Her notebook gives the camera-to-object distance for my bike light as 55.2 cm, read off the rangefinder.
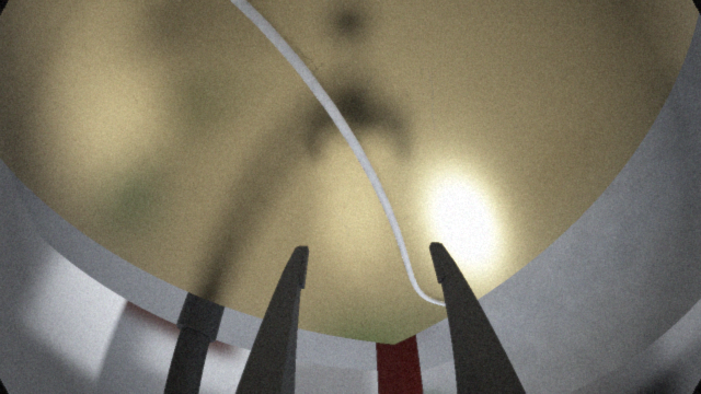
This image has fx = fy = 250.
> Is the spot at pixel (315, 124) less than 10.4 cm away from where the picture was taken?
no
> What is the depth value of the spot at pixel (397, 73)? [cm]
The spot at pixel (397, 73) is at a depth of 12.1 cm.
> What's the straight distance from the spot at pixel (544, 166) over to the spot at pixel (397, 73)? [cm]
From the spot at pixel (544, 166) to the spot at pixel (397, 73) it is 14.5 cm.
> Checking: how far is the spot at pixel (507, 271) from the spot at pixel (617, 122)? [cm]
Straight-line distance, the spot at pixel (507, 271) to the spot at pixel (617, 122): 21.5 cm.
